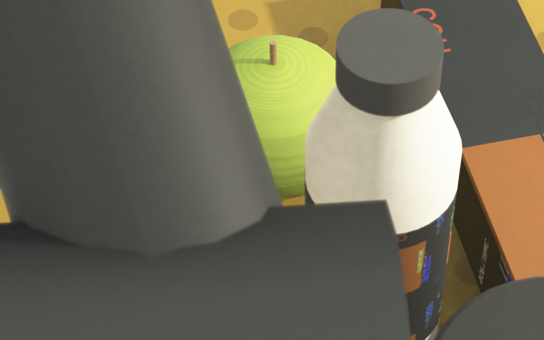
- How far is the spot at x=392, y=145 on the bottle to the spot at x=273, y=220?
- approximately 14.8 centimetres
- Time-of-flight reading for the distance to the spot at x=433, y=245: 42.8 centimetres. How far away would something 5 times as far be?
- 214 centimetres
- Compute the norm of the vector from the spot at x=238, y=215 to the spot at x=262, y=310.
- approximately 2.2 centimetres
